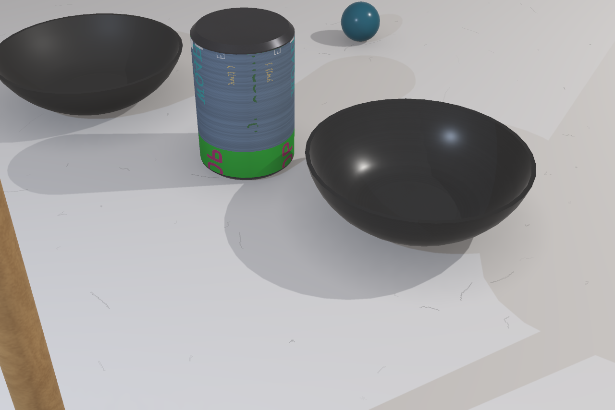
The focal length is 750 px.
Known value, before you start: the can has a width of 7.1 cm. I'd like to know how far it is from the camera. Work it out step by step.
Actual size = 7.1 cm (from the question)
Edge pixels: (195, 93), (294, 93)
Size in the image = 294 - 195 = 99 px
Depth = focal length · actual size / size in the image = 750 · 7.1 / 99 = 53.8 cm
